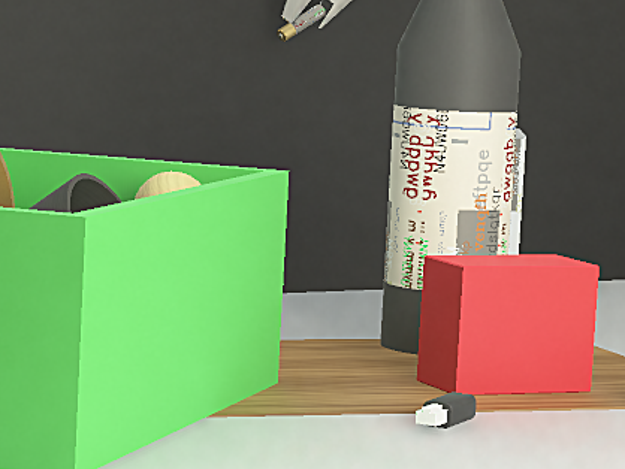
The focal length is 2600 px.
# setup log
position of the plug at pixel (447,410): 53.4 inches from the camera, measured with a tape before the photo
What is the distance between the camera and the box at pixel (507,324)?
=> The z-distance from the camera to the box at pixel (507,324) is 57.5 inches.
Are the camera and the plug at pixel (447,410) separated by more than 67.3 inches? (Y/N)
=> N
